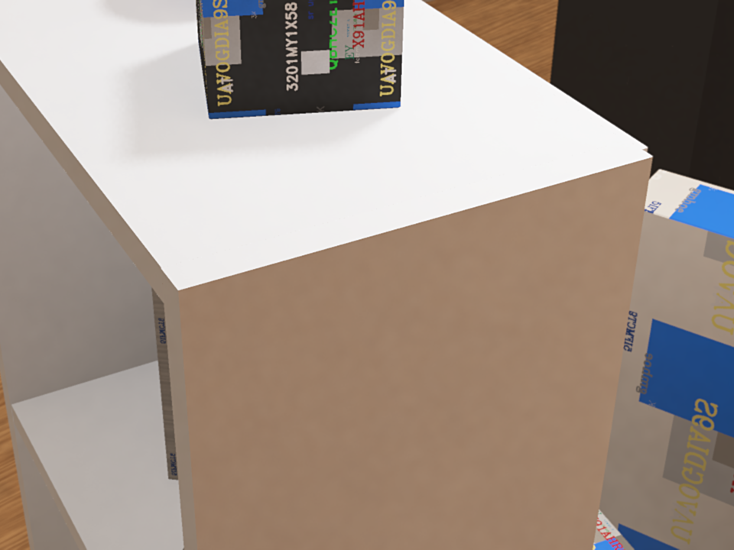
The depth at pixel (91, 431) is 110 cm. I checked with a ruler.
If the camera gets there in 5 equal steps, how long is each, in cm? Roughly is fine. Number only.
22
